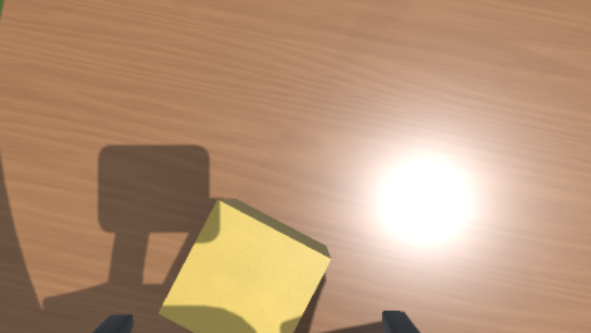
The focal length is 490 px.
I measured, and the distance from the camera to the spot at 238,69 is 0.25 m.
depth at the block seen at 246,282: 0.193 m
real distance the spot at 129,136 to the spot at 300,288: 0.121 m
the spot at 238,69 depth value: 0.25 m
